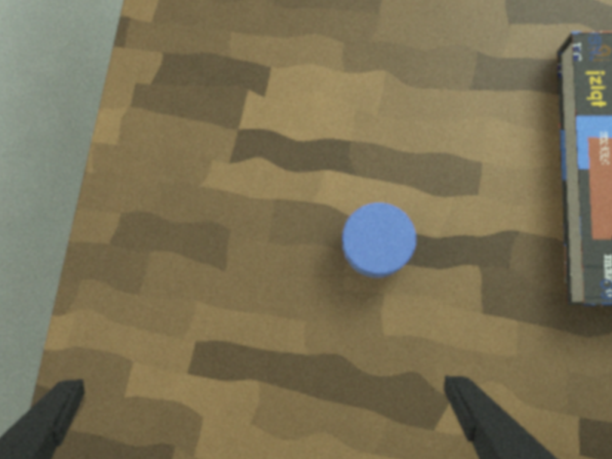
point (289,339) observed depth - 28.4 cm
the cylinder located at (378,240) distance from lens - 26.7 cm
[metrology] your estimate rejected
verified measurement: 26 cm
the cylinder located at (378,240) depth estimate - 26 cm
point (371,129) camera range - 28.9 cm
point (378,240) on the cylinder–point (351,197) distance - 3.3 cm
